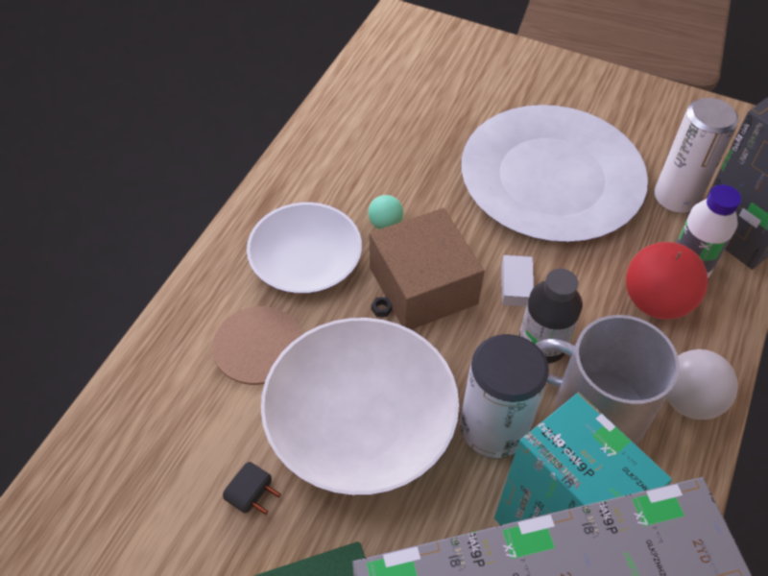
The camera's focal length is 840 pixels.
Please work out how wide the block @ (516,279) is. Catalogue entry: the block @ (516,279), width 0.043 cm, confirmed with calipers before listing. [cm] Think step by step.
0.043 cm can't be right, so I'll go by the picture.
Distance from the camera ≈ 88.8 cm
Endpoints: (502, 280), (532, 280)
Size in pixels = 532 - 502 = 30 px
True size = distance from the camera · size in pixels / focal length = 88.8 · 30 / 840 = 3.2 cm
